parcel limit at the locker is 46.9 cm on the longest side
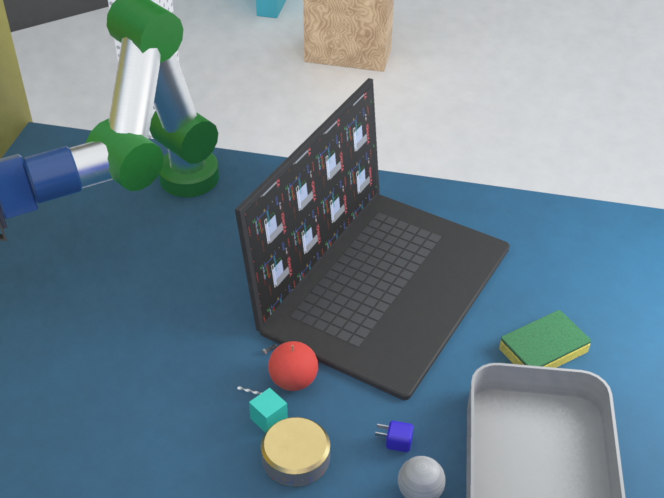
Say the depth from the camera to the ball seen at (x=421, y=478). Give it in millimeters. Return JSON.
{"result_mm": 1145}
